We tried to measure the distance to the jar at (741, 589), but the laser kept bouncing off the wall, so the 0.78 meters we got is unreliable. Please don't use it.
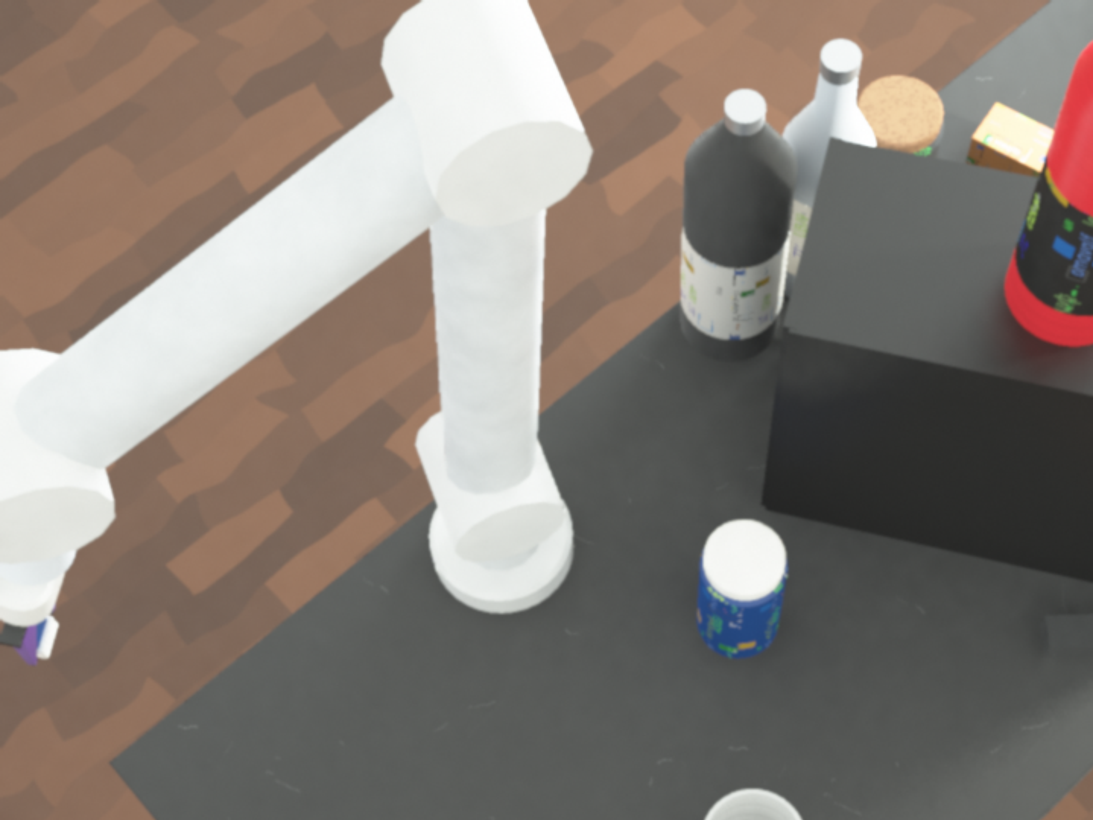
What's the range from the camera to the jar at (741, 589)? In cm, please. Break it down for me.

Physical span ≈ 6.3 cm
Edge pixels: (700, 587), (783, 591)
Apparent span = √((783 − 700)² + (591 − 587)²) = 83 px
Focal length ≈ 1840 px
Depth = focal length × physical span / apparent span = 1840 × 6.3 / 83 = 139.7 cm
